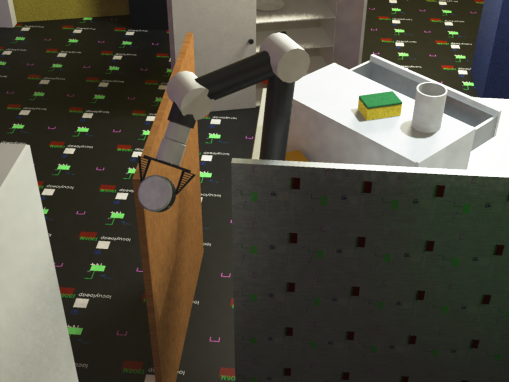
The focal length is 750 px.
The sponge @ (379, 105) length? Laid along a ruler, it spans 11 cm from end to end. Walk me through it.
Physical size ≈ 11.0 cm, as given
No estimate is needed, so the answer is 11.0 cm.
